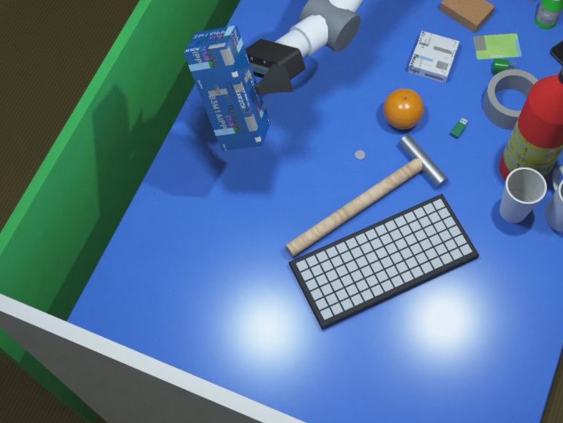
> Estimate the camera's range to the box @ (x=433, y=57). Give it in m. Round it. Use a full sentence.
The camera sees the box @ (x=433, y=57) at a depth of 1.6 metres.
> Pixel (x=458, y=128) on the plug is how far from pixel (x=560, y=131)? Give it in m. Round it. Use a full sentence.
Going straight from pixel (x=458, y=128) on the plug to pixel (x=560, y=131) covers 0.3 metres.
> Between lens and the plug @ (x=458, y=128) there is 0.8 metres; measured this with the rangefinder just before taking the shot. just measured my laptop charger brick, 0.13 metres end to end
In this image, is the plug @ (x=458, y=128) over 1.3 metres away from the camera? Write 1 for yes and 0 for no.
0
